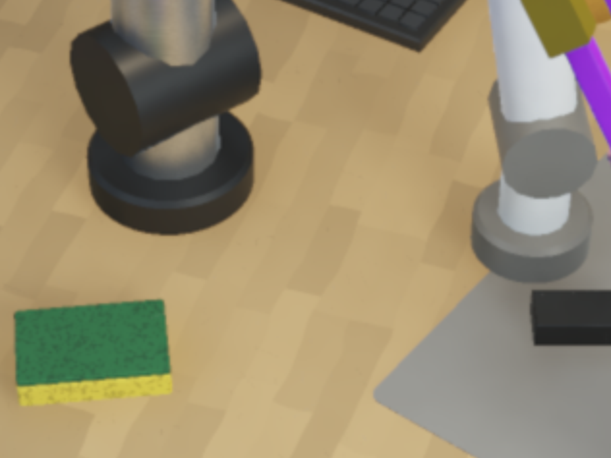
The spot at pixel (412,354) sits 149 cm from the camera.
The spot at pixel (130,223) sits 157 cm from the camera.
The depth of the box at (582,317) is 148 cm.
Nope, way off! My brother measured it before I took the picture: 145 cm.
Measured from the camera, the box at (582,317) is 145 cm away.
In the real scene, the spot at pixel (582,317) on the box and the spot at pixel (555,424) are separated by 8 cm, point to point.
